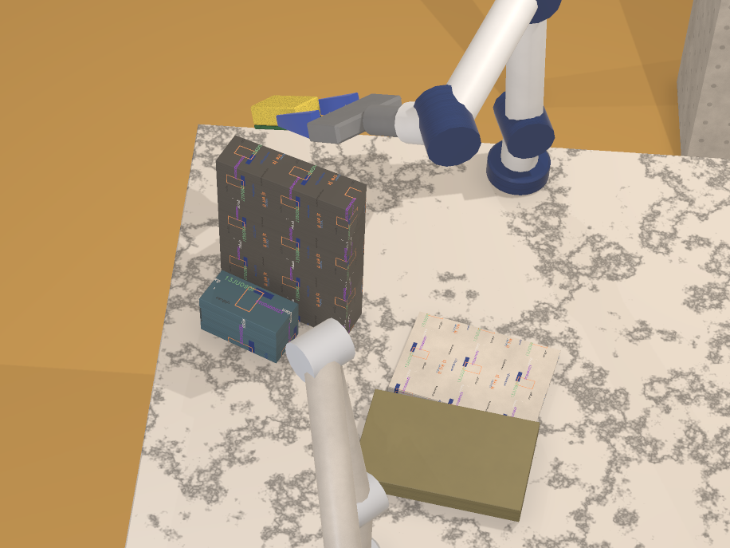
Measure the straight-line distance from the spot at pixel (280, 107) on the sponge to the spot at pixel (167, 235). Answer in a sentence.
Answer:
It comes to 1.06 m.
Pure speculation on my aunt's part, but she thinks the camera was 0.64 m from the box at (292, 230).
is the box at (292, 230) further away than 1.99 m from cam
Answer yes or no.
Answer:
yes
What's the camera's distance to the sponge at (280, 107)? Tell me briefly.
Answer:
Roughly 2.78 m from the viewpoint.
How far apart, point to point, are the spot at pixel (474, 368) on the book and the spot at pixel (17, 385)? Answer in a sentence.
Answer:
They're about 1.13 m apart.
